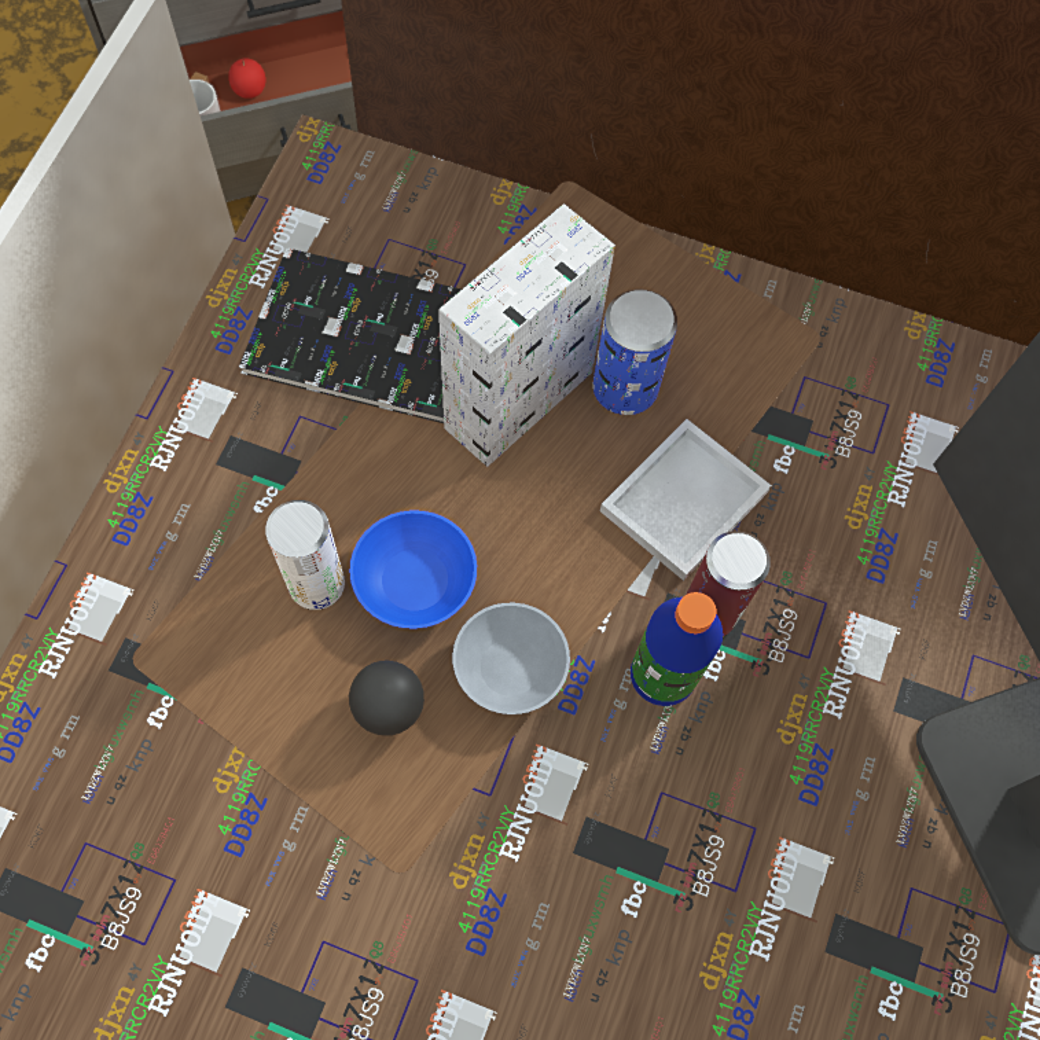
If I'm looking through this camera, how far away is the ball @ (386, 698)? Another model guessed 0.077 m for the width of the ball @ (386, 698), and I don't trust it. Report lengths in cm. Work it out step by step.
True size ≈ 6.4 cm
Edges: (349, 698), (423, 698)
Size in the image = 423 - 349 = 74 px
Focal length ≈ 1160 px
Distance = focal length · true size / size in the image = 1160 · 6.4 / 74 = 100.3 cm
